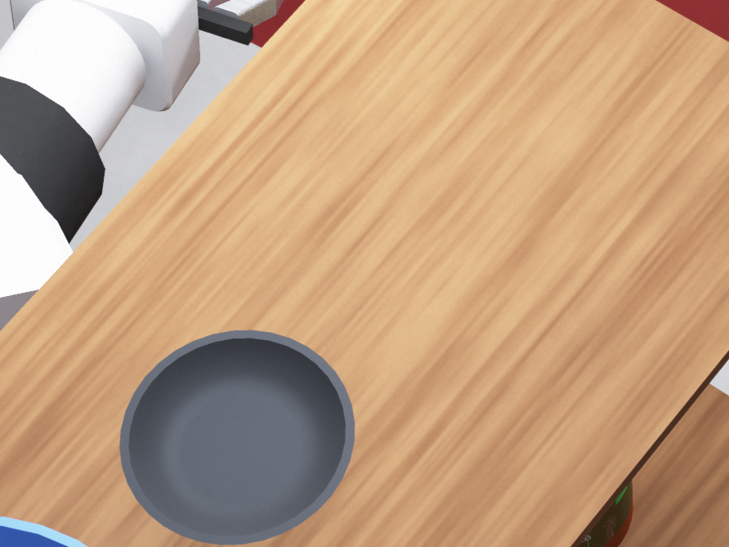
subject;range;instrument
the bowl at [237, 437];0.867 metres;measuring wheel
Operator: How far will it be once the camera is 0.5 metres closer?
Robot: 0.367 metres
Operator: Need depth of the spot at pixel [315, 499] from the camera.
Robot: ~0.843 metres
